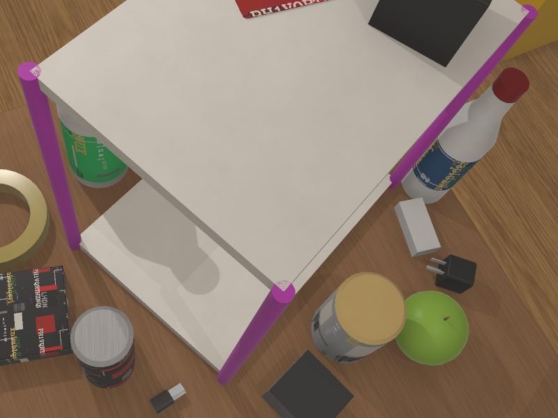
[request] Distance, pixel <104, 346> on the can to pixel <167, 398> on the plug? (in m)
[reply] 0.136
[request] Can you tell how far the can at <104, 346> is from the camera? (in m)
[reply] 0.562
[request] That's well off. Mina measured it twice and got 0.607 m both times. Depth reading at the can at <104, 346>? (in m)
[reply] 0.607
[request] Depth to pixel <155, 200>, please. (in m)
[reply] 0.812
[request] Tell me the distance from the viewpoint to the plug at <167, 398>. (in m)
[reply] 0.723
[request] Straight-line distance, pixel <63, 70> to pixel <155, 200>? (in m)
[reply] 0.353
